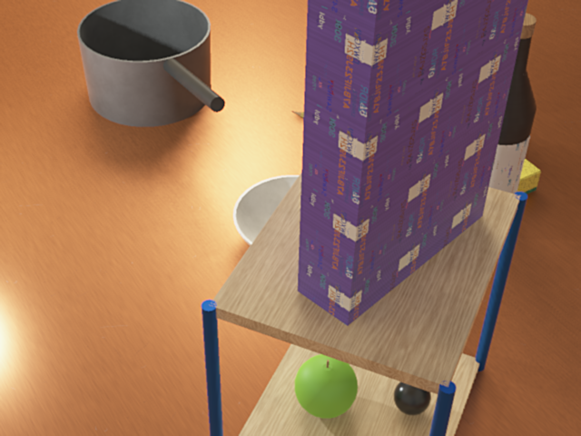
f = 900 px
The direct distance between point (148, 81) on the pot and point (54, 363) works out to 0.471 m.
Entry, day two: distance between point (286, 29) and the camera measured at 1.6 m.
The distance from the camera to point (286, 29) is 1.6 m.
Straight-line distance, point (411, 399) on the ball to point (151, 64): 0.635 m.
